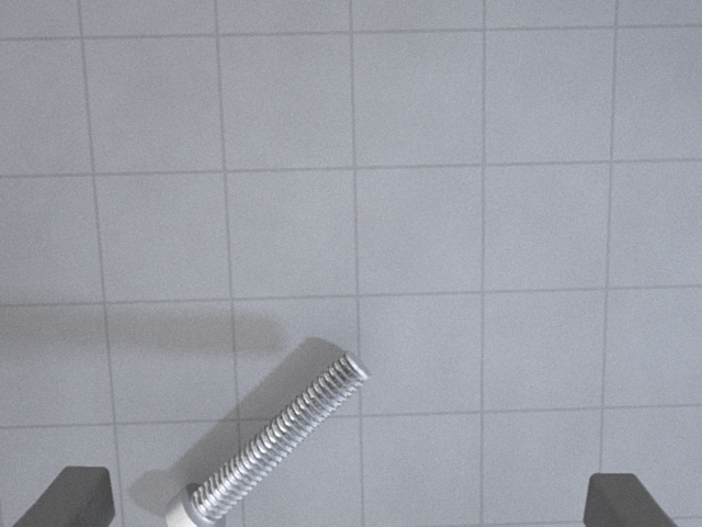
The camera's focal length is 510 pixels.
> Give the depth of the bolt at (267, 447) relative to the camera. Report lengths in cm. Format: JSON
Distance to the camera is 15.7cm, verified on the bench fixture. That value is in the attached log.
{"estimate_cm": 15.7}
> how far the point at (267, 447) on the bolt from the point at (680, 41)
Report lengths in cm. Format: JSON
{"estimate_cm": 18}
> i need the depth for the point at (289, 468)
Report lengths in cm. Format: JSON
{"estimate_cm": 17.3}
